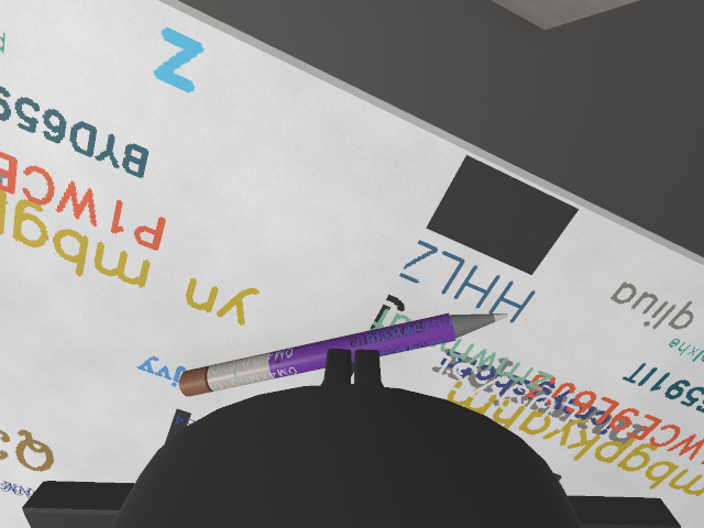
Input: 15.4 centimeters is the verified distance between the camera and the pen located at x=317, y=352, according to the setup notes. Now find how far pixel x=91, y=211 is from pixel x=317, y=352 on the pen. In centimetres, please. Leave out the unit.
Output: 9.8
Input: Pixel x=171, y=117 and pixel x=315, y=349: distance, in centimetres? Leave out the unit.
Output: 9.7
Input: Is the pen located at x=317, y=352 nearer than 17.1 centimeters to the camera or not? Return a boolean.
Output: True
